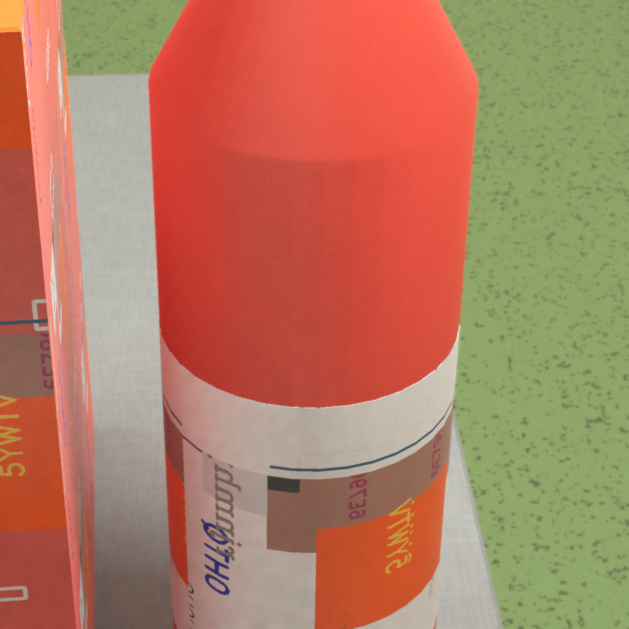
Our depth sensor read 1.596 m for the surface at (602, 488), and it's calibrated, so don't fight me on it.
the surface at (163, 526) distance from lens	0.594 m
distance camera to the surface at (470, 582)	0.574 m
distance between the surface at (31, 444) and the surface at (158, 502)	0.205 m
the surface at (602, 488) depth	1.596 m
